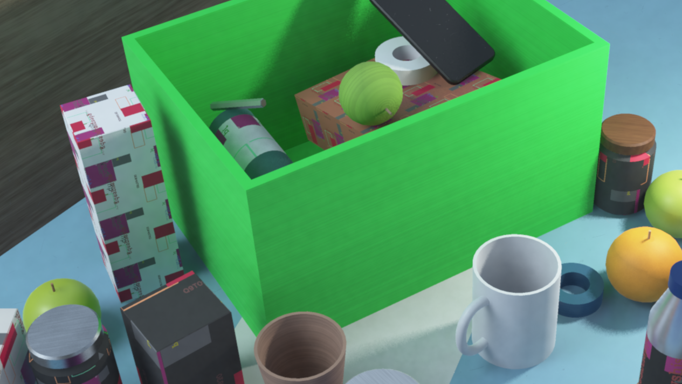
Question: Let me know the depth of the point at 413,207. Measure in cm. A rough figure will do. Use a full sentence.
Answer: The camera sees the point at 413,207 at a depth of 110cm.

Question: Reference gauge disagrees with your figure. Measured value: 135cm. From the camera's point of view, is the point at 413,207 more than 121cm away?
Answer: yes

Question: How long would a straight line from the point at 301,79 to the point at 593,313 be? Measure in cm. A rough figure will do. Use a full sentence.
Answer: The vector from the point at 301,79 to the point at 593,313 has a length of 54cm.

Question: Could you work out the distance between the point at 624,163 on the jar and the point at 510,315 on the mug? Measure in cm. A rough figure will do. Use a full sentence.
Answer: The point at 624,163 on the jar and the point at 510,315 on the mug are 31cm apart.

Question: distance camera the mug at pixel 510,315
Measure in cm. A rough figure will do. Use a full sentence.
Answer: The mug at pixel 510,315 has a depth from the camera of 128cm.

